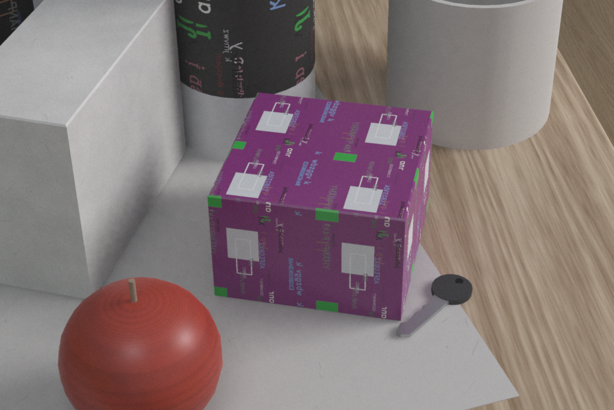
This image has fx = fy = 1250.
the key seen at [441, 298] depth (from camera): 56.9 cm
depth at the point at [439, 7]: 62.7 cm
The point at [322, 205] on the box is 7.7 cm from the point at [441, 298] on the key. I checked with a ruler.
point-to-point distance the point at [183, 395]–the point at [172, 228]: 15.3 cm
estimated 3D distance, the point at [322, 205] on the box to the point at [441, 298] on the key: 7.7 cm
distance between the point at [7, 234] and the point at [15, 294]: 3.2 cm
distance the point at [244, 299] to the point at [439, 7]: 17.8 cm
